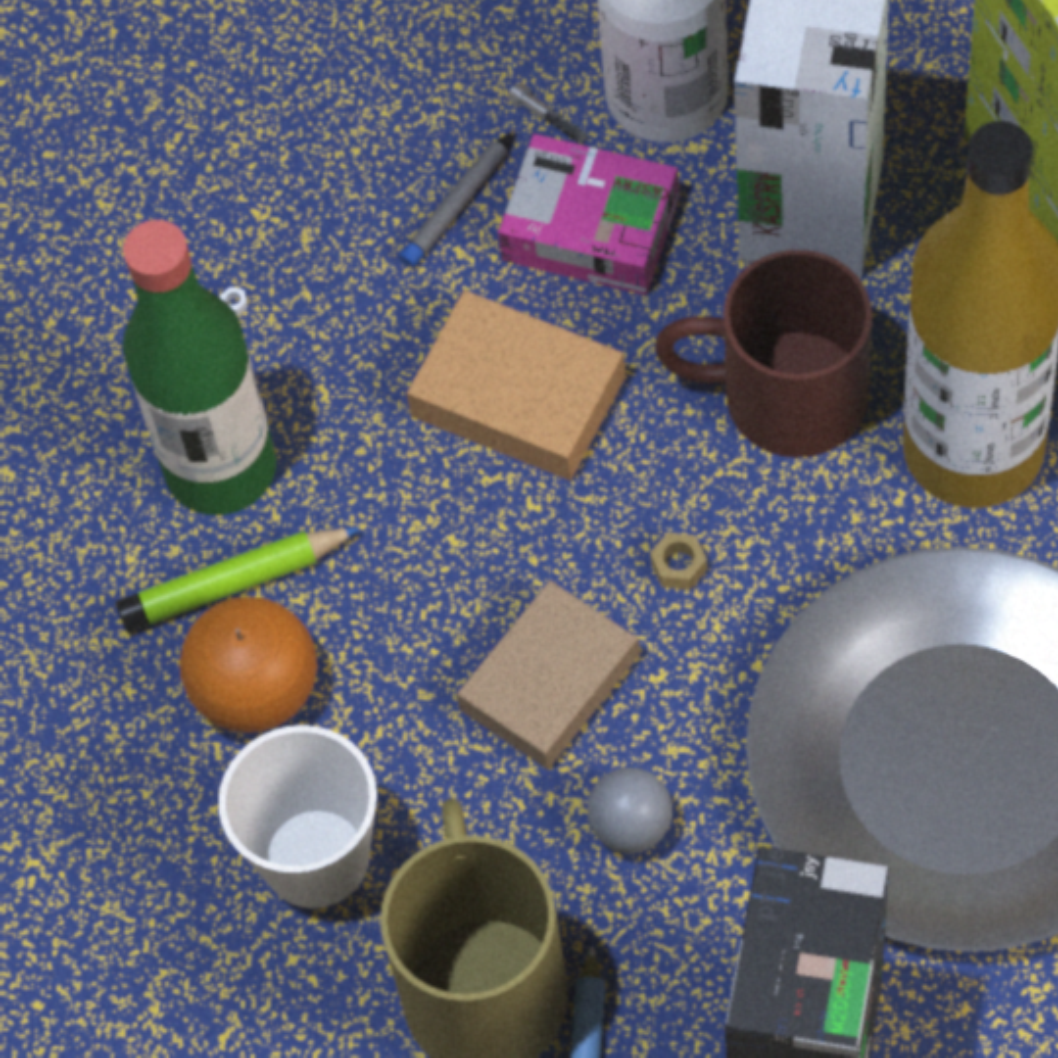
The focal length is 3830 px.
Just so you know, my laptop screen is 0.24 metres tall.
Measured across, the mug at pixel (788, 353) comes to 0.1 metres.
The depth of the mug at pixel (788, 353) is 2.06 metres.
